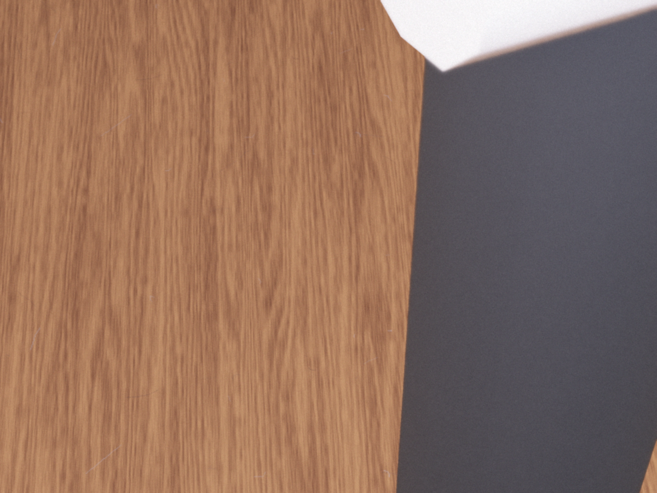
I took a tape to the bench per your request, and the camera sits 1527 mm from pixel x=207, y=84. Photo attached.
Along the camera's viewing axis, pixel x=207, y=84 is 1527 mm out.
